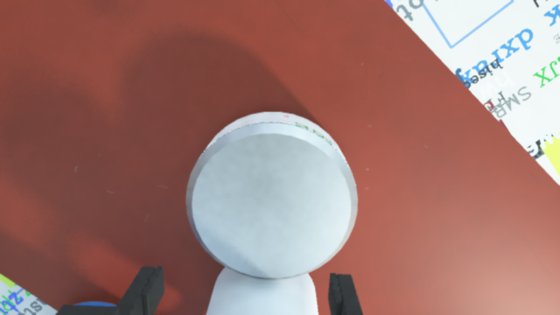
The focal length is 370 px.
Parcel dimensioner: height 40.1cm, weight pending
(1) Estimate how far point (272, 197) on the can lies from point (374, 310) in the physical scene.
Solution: around 11.9cm
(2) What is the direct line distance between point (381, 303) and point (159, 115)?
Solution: around 17.8cm
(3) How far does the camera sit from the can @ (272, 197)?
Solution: around 17.8cm
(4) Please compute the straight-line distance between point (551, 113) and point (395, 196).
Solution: around 9.3cm
